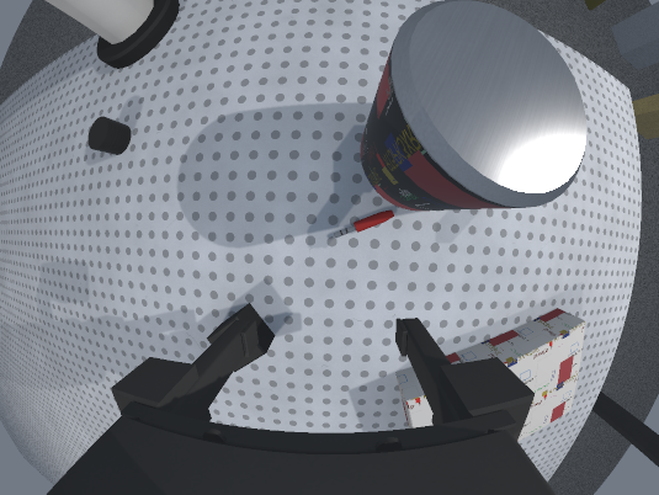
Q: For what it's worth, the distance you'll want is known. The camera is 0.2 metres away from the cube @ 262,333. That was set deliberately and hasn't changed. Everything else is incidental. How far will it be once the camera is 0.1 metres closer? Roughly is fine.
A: It works out to 0.1 metres.
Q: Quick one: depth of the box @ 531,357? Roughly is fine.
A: 0.17 metres.
